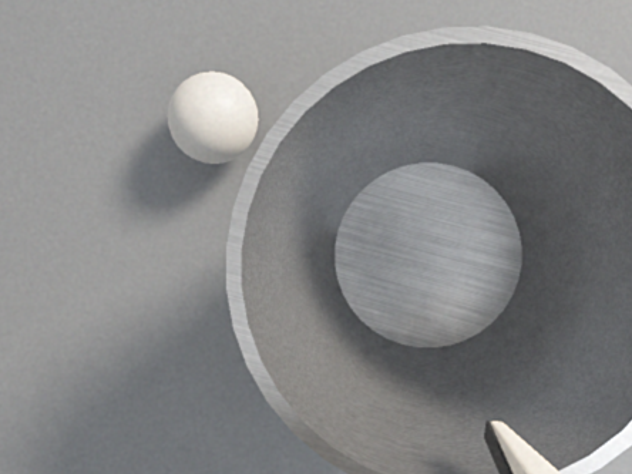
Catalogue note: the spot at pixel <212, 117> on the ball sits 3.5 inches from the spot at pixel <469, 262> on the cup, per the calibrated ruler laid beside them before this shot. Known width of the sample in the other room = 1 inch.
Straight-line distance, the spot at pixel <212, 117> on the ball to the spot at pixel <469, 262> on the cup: 3.5 inches.
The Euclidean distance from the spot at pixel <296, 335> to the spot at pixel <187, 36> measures 4.5 inches.
